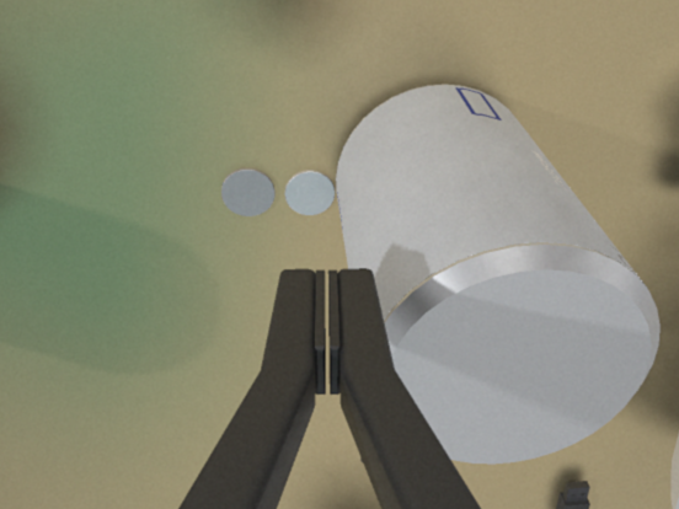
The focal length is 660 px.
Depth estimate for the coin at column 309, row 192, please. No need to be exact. 0.25 metres.
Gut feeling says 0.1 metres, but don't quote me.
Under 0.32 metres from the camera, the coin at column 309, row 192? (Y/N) Y
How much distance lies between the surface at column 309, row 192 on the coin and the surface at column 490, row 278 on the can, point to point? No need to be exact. Just about 0.12 metres.
